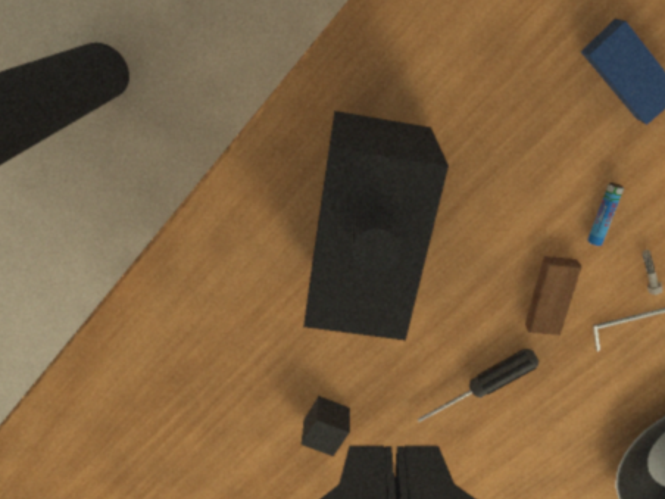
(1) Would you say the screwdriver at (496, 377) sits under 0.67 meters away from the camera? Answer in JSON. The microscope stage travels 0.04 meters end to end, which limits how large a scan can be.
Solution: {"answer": true}
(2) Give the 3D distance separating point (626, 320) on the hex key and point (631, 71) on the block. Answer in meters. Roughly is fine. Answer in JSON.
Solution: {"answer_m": 0.19}
